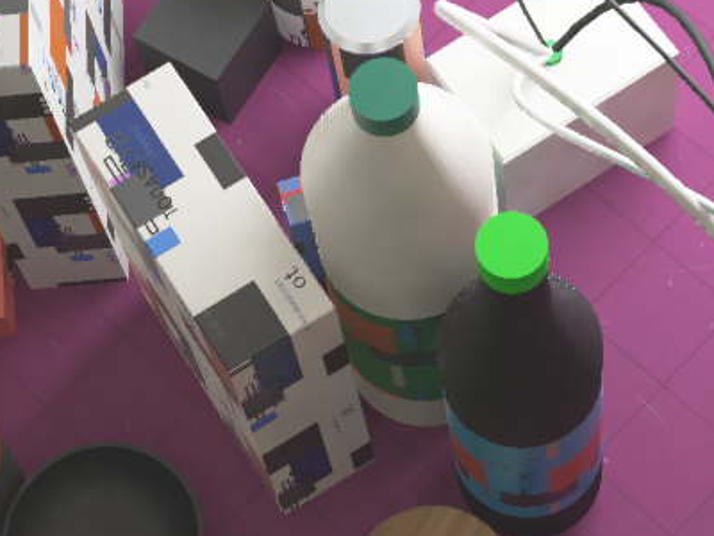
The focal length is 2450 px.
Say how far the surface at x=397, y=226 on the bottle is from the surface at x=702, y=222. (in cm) 13.7
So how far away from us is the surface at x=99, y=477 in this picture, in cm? 130.5
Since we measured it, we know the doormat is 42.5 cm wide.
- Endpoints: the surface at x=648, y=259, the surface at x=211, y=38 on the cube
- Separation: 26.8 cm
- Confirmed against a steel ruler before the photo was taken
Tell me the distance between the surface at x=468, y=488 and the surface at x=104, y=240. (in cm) 23.6
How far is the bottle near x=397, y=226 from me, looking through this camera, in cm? 108.5
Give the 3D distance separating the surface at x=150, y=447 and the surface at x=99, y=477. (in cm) 3.4
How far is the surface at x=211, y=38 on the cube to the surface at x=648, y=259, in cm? 26.8
